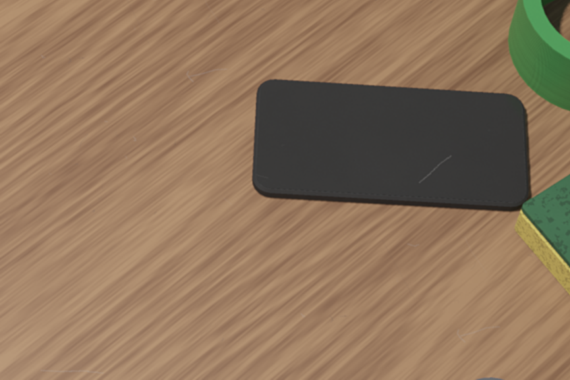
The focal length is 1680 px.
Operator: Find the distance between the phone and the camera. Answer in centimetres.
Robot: 95.2 centimetres
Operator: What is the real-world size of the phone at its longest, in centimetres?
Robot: 15.5 centimetres
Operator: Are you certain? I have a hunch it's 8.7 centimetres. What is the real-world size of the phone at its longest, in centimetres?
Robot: 15.5 centimetres
